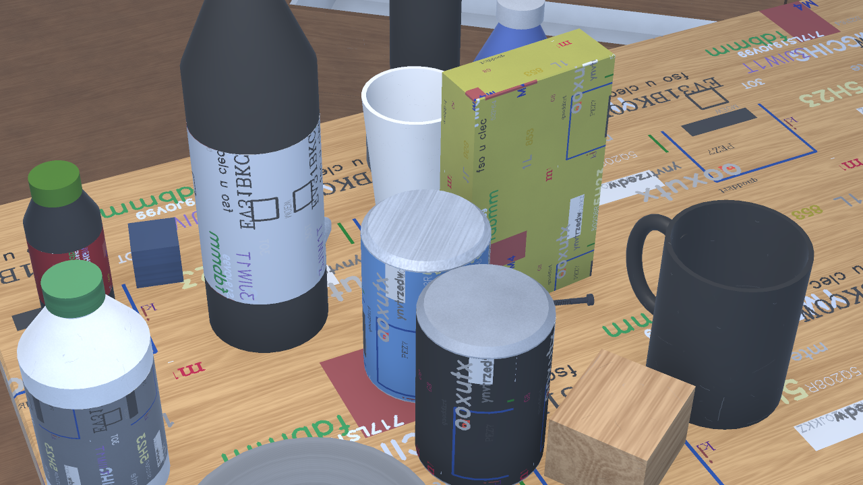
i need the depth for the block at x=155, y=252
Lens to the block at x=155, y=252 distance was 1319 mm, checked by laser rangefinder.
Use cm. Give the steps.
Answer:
Distance from the camera = 131.9 cm (from the question)
So the depth is 131.9 cm.
